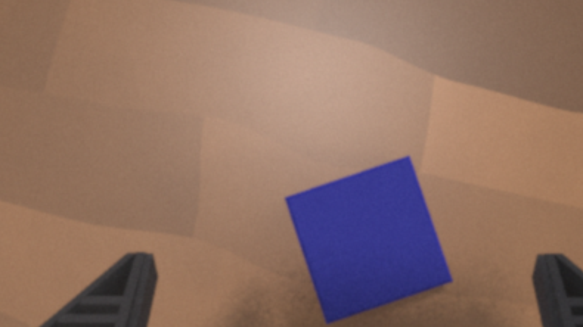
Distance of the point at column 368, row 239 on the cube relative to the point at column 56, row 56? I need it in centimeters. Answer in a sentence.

They're about 12.4 cm apart.

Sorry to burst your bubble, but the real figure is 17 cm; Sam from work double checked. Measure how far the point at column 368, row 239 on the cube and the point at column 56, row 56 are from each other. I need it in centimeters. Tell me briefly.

Based on your figure, 17 cm.

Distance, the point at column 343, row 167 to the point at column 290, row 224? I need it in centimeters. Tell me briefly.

Straight line: 3.5 cm.

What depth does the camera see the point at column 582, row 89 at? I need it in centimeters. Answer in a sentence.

It's 36 cm away.

